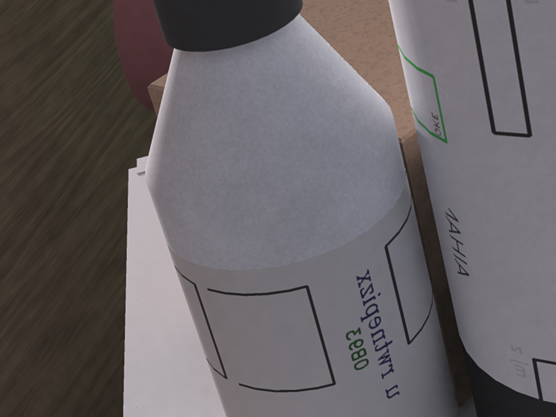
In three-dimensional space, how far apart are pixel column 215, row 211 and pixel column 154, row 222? Around 8.2 inches
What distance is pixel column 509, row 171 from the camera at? Around 9.8 inches
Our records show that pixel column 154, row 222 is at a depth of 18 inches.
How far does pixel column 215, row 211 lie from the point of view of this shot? Around 10.1 inches
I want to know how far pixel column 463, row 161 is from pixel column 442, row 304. Around 3 inches
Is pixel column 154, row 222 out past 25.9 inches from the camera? Nope
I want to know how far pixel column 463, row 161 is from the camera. Around 9.8 inches
